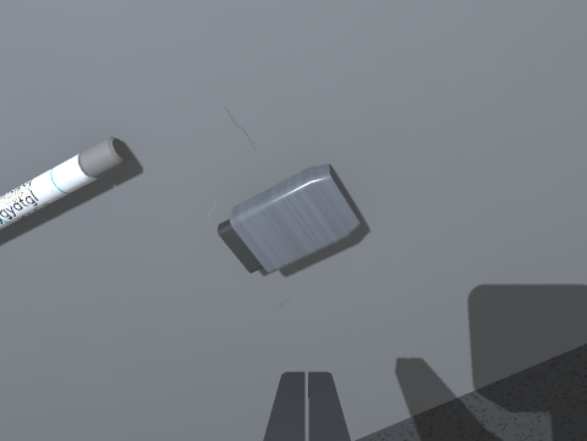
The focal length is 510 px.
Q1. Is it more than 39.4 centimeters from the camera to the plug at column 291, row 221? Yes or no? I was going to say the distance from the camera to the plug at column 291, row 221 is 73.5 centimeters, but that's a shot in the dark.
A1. No

